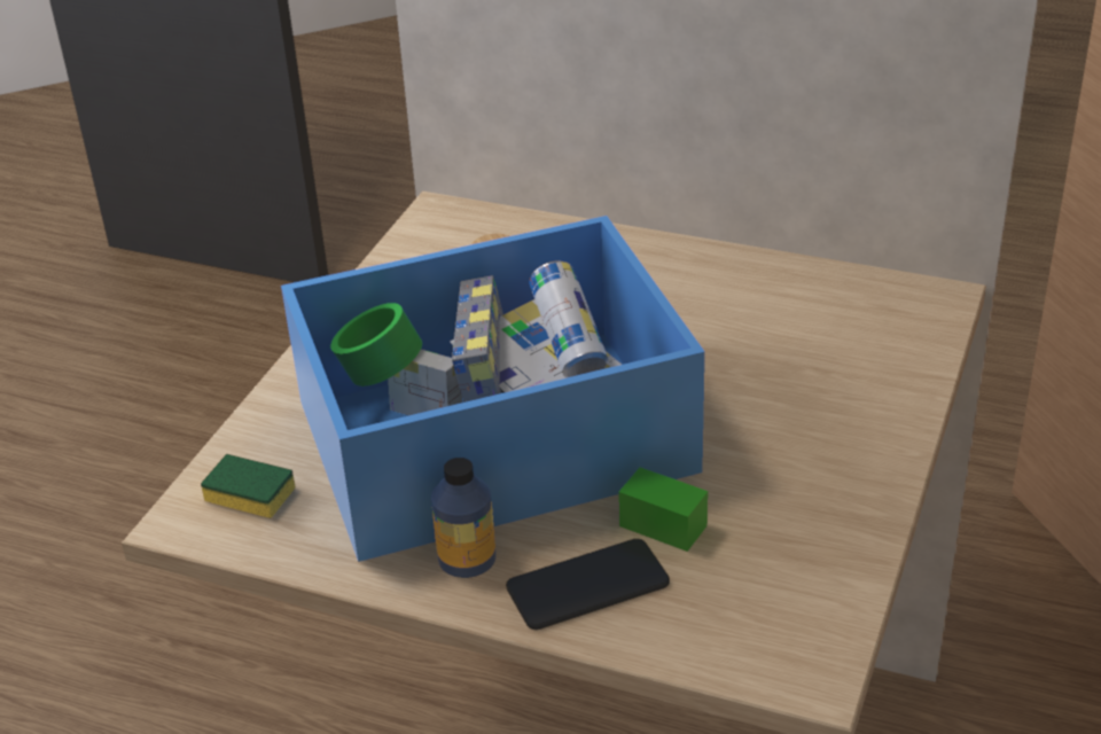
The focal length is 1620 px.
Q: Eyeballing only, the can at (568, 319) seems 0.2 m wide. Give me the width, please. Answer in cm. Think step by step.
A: Depth ≈ 178.9 cm
Edge pixels: (546, 326), (589, 310)
Apparent size = √((589 − 546)² + (326 − 310)²) = 46 px
Physical size = depth × apparent size / focal length = 178.9 × 46 / 1620 = 5.1 cm
